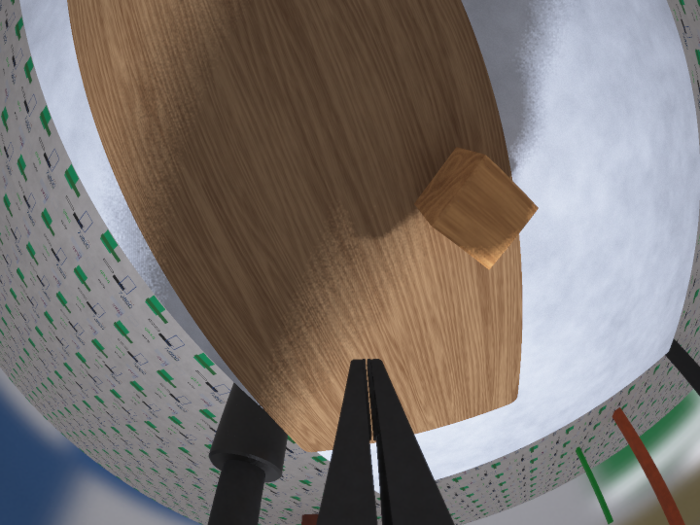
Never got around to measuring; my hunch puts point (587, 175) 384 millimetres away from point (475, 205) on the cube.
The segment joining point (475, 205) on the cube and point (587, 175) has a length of 114 millimetres.
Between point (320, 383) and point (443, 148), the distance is 191 millimetres.
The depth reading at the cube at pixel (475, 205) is 118 millimetres.
